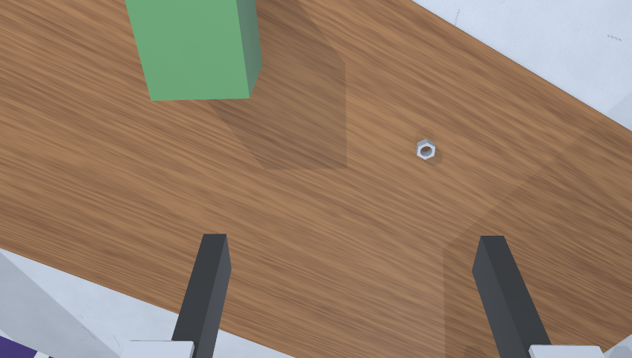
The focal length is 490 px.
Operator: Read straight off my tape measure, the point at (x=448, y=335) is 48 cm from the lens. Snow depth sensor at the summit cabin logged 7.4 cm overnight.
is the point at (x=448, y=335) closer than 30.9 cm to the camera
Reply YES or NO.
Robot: NO.
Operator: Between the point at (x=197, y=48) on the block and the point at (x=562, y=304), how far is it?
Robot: Roughly 39 cm.
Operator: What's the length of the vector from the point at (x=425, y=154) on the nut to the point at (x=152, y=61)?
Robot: Roughly 19.9 cm.
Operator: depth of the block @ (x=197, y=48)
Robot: Roughly 27.2 cm.
